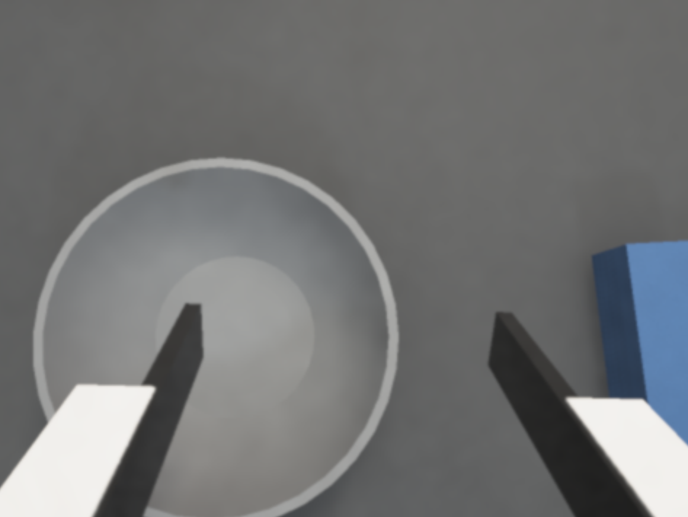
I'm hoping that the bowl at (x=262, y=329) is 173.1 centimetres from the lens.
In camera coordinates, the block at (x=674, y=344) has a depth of 19.1 centimetres.
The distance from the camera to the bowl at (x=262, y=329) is 20.9 centimetres.
